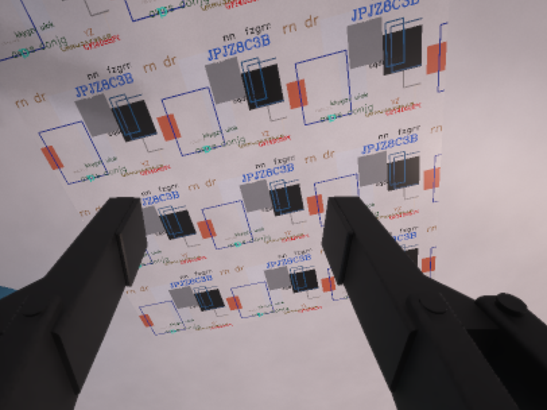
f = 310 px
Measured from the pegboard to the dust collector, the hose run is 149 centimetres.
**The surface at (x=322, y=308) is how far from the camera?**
I'd say 24.1 centimetres.

